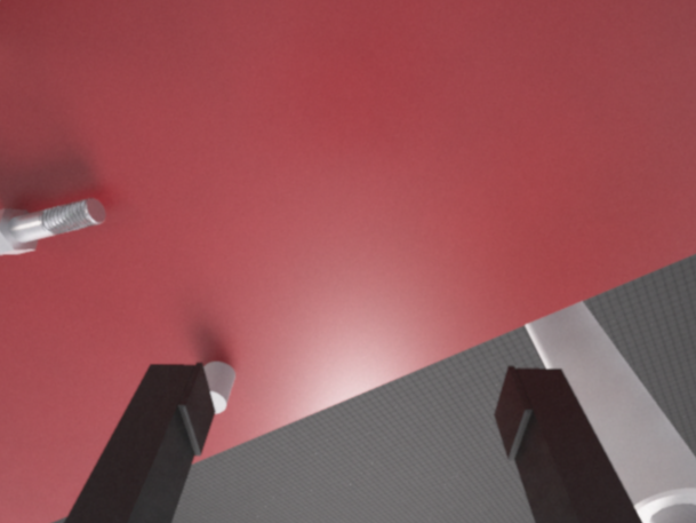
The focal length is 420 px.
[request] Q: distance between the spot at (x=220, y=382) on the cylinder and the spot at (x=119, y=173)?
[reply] Roughly 6.4 inches in a straight line.
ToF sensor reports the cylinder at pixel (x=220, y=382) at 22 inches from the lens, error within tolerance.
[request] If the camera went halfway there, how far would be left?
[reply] It works out to 11 inches.
